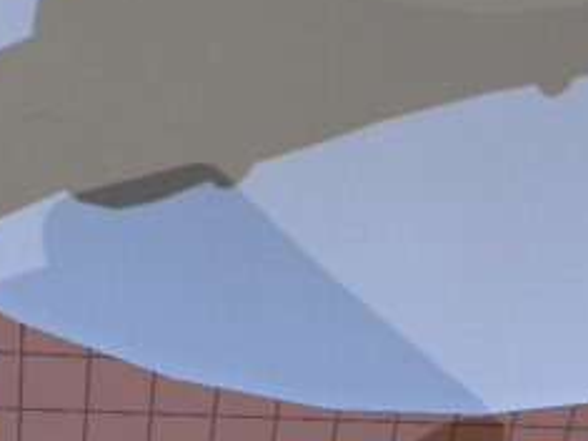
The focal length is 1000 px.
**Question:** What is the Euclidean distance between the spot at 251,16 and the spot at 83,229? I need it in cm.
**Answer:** 3.2 centimetres

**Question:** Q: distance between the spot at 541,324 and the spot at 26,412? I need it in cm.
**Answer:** 7.3 centimetres

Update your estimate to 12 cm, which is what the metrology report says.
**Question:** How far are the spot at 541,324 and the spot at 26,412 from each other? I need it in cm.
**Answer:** 12 centimetres

